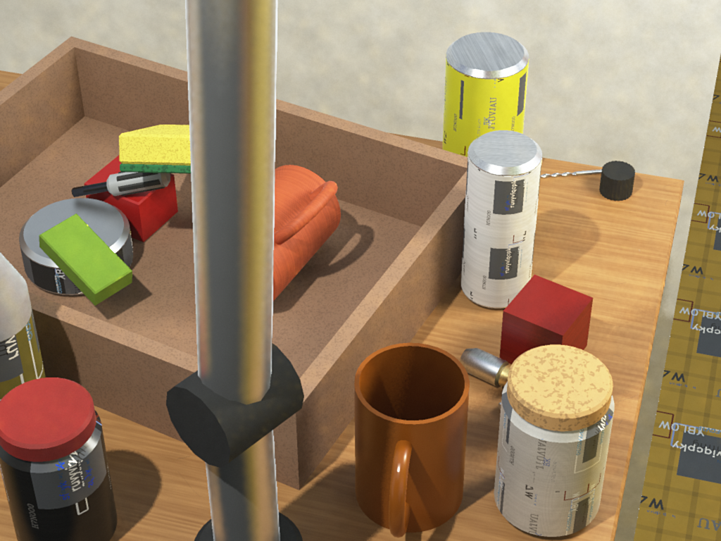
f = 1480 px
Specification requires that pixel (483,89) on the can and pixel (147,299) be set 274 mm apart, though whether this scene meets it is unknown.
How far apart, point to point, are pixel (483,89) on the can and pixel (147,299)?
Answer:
309 mm
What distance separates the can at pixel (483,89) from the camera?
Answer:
1165 mm
